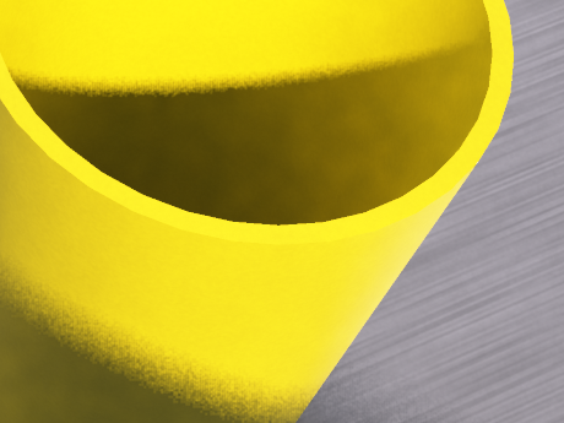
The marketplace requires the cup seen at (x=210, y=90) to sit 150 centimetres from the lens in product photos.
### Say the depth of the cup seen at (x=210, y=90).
53.1 centimetres.

